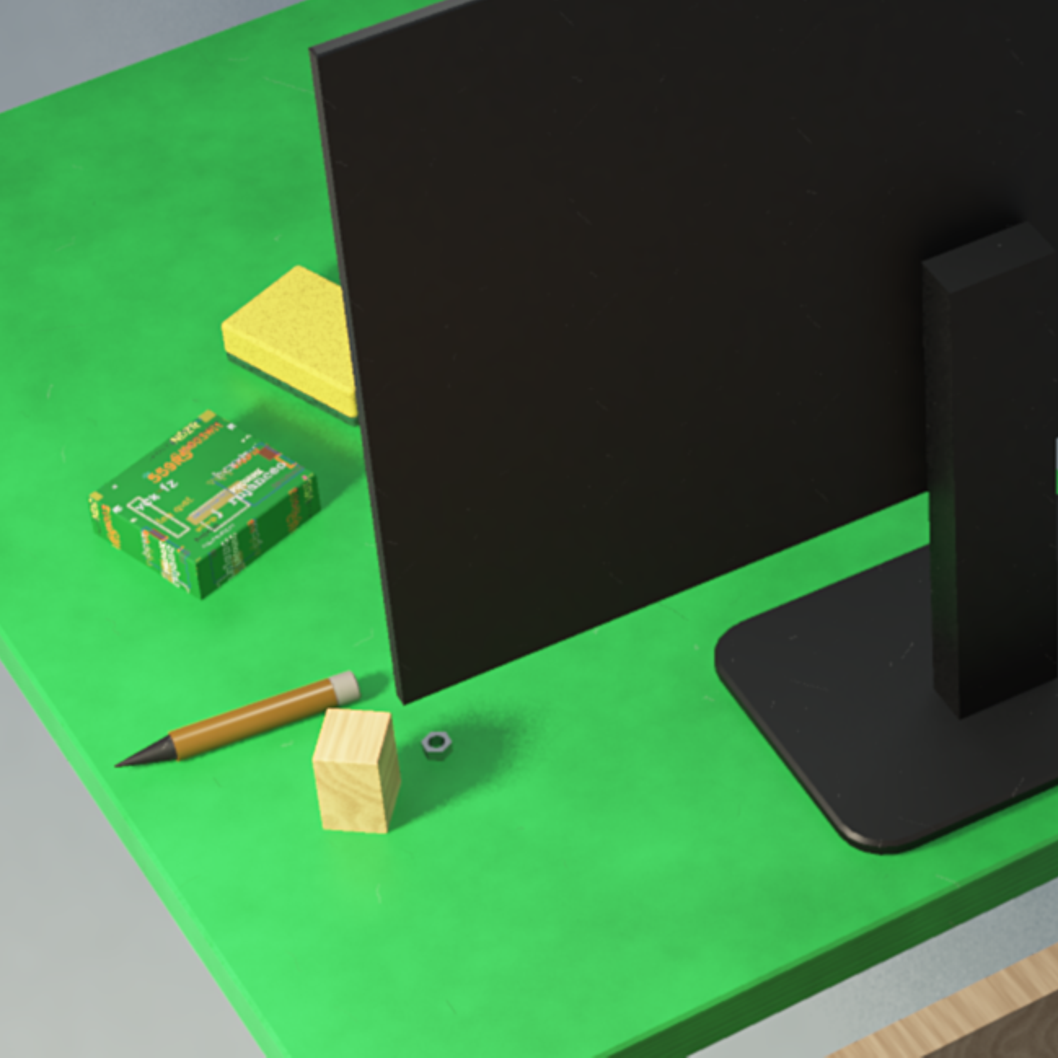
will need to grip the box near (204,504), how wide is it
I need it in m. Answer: 0.09
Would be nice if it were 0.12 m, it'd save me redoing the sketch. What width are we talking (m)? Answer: 0.09
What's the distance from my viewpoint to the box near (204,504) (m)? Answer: 2.34
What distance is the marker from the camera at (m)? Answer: 2.25
